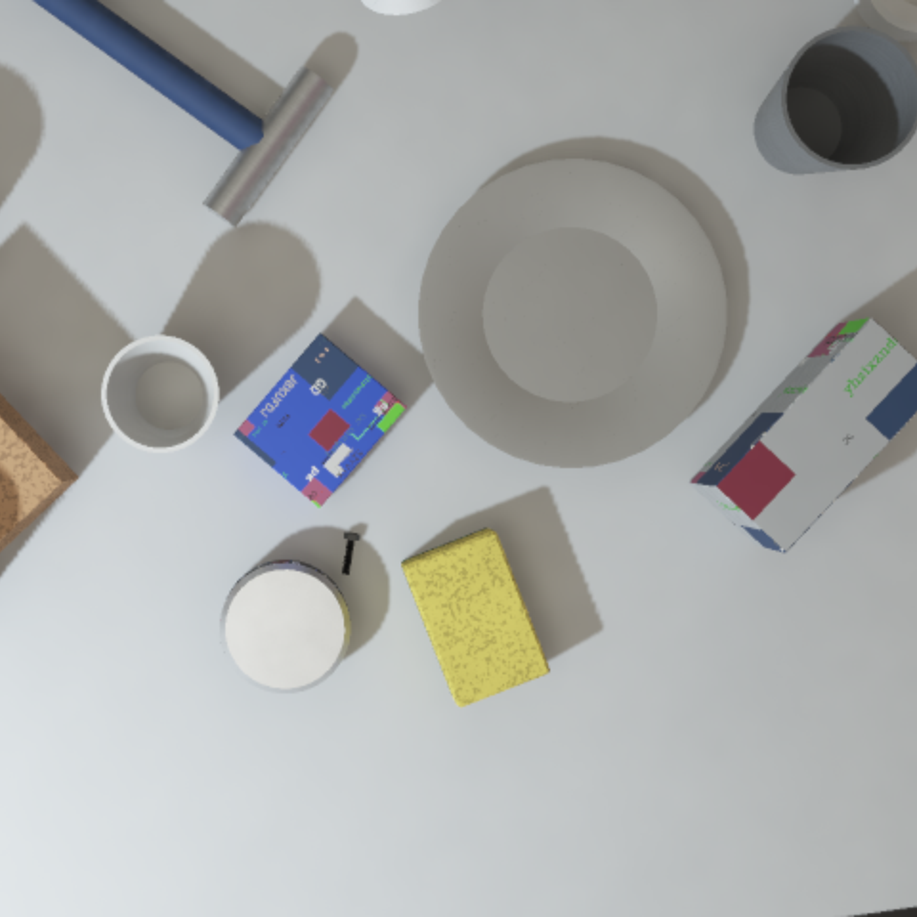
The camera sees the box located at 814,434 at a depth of 109.1 cm.
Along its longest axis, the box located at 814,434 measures 14.9 cm.
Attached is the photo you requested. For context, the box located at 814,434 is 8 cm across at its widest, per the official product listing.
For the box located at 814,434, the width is 8 cm.
